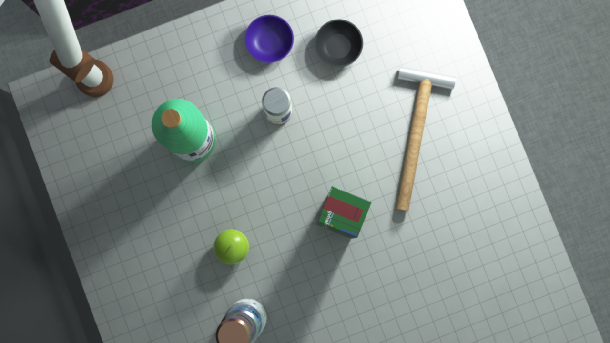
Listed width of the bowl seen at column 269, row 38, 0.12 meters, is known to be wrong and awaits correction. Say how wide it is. Roughly 0.09 meters.
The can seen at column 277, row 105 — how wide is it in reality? Roughly 0.05 meters.
